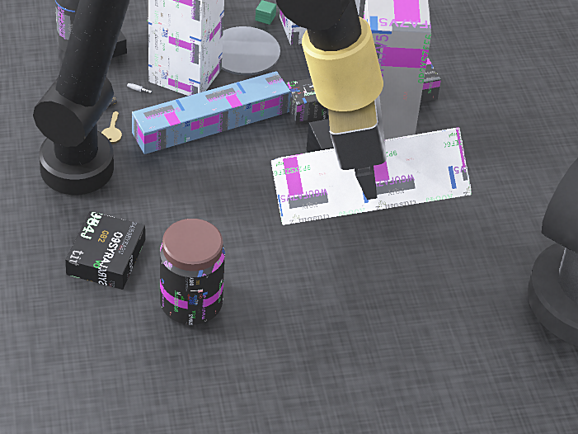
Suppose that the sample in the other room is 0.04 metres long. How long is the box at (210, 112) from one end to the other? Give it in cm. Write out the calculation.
Depth: about 181.1 cm
Opposite edges: (133, 134), (288, 89)
Size in the image = sqrt((288 - 133)^2 + (134 - 89)^2) = 161 px
Focal length: about 1440 px
Actual size = depth * size in the image / focal length = 181.1 * 161 / 1440 = 20.2 cm
